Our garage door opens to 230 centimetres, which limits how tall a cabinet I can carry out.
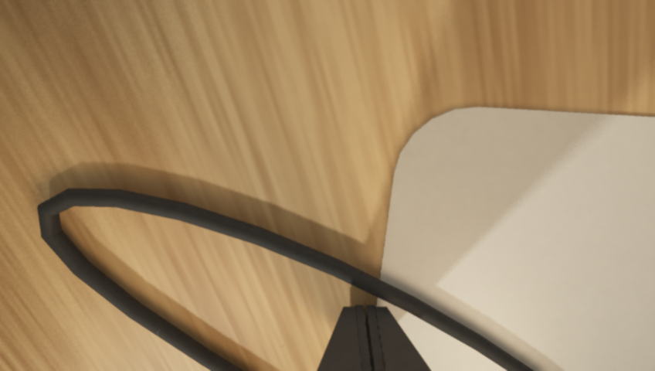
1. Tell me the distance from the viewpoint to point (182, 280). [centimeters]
11.2 centimetres
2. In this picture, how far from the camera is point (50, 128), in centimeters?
9.5 centimetres
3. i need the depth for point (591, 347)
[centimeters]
12.1 centimetres
